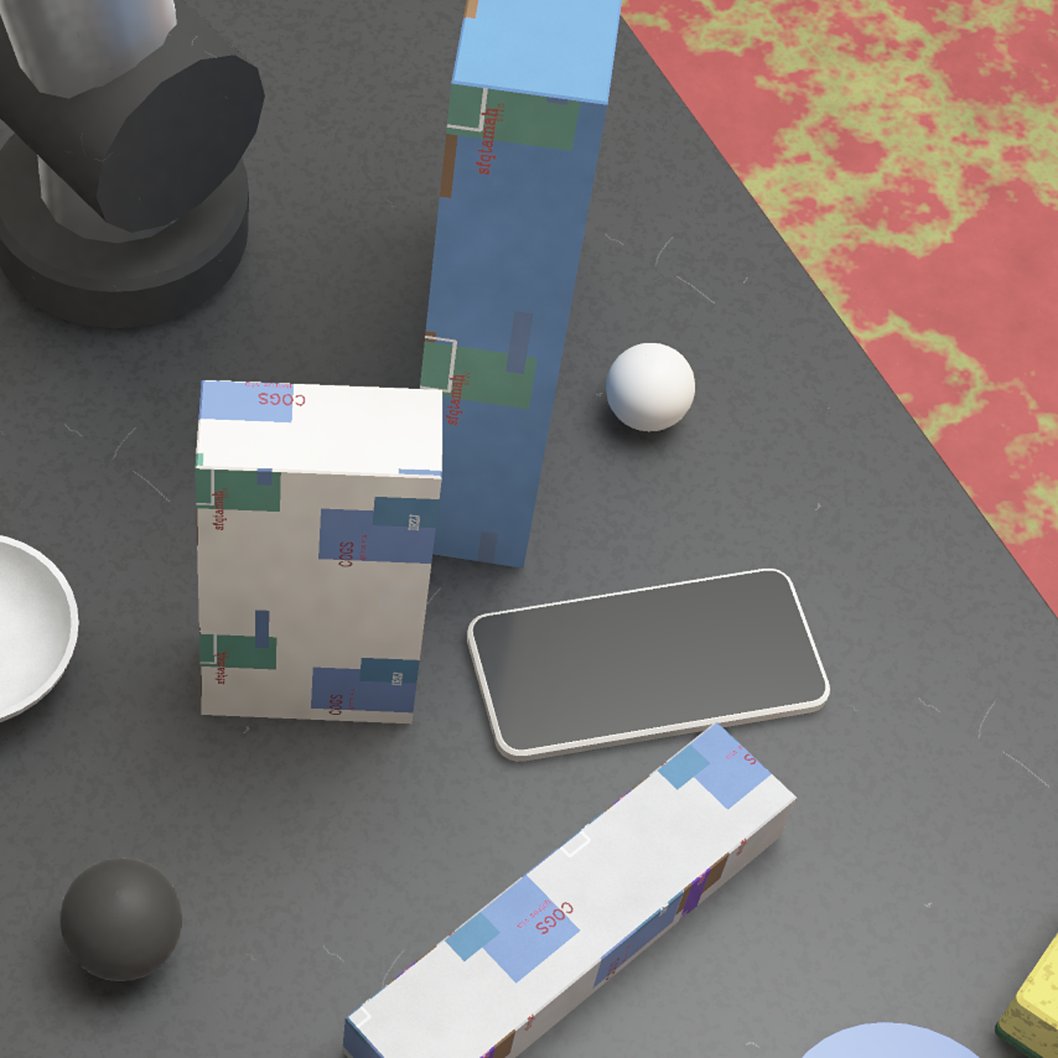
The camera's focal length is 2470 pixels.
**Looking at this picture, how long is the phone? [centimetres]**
14.5 centimetres

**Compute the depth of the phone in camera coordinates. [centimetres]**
104.8 centimetres

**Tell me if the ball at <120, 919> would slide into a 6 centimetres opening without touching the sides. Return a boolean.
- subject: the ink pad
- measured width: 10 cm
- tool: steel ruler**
True

